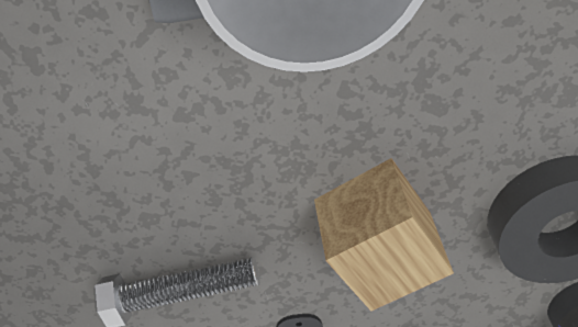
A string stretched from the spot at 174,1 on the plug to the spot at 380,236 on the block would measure 135 mm.
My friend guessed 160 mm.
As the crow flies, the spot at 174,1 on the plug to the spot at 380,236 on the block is 135 mm.
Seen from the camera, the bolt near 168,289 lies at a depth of 354 mm.
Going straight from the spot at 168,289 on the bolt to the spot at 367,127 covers 132 mm.
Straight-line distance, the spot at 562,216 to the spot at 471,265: 53 mm.
